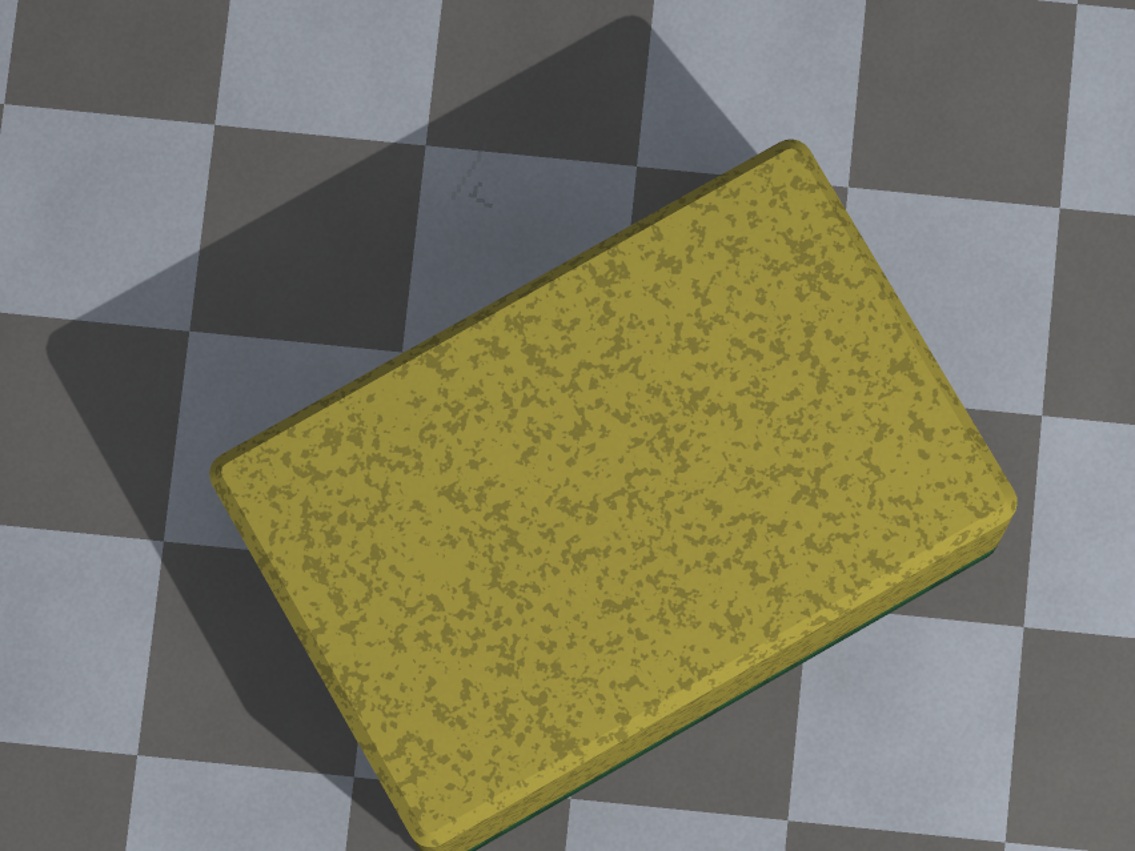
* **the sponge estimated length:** 10 centimeters
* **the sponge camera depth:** 63 centimeters
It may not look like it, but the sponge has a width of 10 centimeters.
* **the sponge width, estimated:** 10 centimeters
